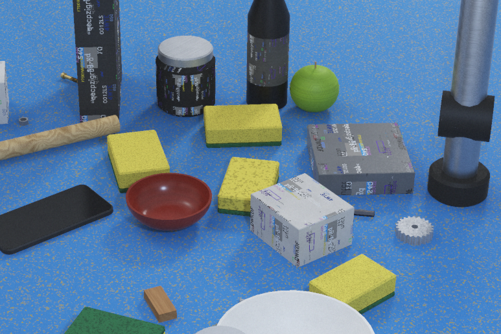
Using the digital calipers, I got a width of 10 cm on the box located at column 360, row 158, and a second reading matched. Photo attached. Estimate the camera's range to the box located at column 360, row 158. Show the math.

Real size ≈ 10.0 cm (as stated)
Edge pixels: (310, 160), (409, 158)
Apparent size = √((409 − 310)² + (160 − 158)²) = 99 px
Focal length ≈ 1230 px
Distance from the camera = focal length × real size ÷ apparent size = 1230 × 10.0 ÷ 99 = 124.2 cm
